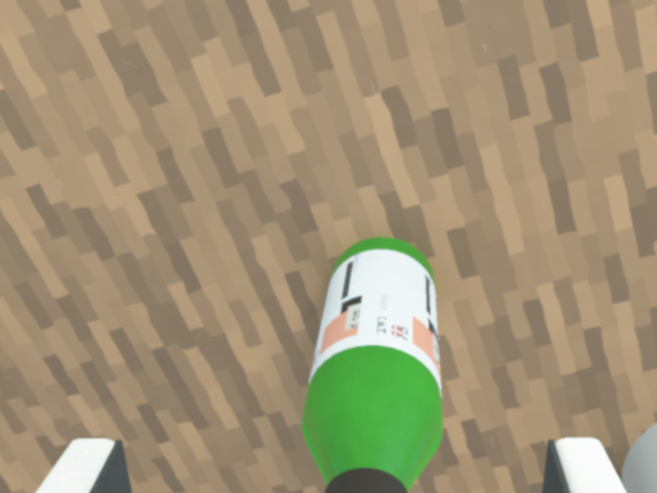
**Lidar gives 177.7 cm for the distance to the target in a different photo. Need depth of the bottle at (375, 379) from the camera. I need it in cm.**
~26.8cm

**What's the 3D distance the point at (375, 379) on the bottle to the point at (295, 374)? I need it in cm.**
~15.7cm

